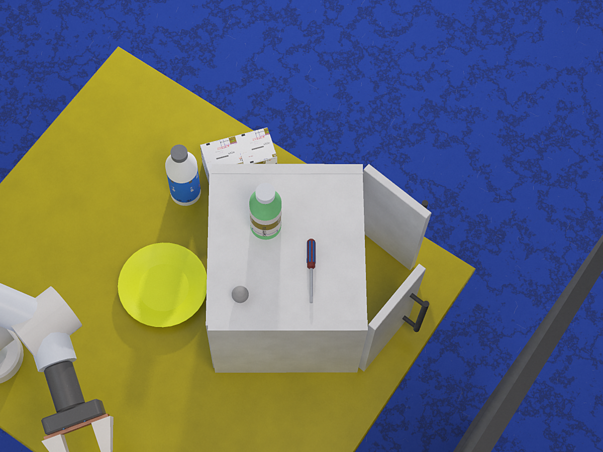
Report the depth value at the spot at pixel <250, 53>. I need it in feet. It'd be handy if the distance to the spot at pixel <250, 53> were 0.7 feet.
11.1 feet
